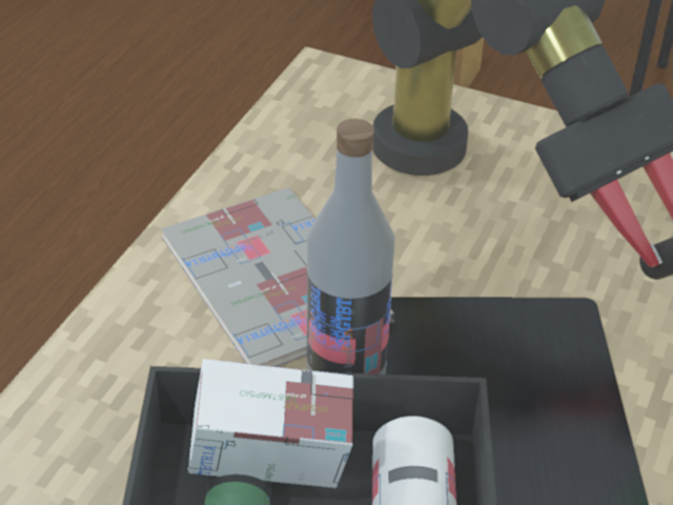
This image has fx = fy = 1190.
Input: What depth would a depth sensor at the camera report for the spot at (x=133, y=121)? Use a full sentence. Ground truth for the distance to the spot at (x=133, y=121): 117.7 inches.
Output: The spot at (x=133, y=121) has a depth from the camera of 117.7 inches.
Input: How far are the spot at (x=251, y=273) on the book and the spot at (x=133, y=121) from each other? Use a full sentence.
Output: Taking depth into account, the spot at (x=251, y=273) on the book and the spot at (x=133, y=121) are 72 inches apart.
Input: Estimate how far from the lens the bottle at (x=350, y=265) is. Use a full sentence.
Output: Along the camera's viewing axis, the bottle at (x=350, y=265) is 39.3 inches out.
